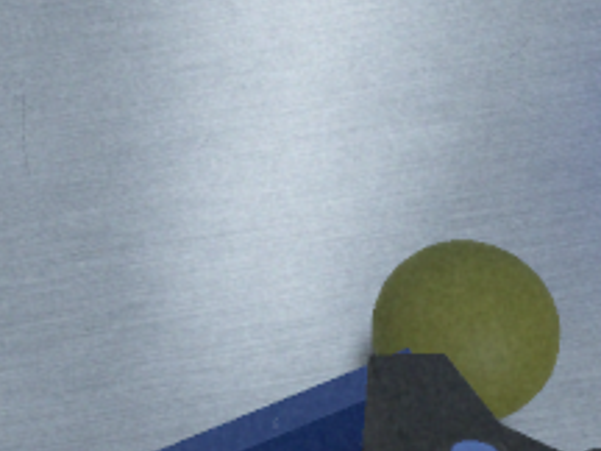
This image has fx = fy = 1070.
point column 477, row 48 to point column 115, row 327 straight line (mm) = 123
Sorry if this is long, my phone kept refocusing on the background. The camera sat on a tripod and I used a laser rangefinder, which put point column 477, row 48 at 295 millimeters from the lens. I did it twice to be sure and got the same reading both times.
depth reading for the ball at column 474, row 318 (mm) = 221
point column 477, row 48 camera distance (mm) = 295
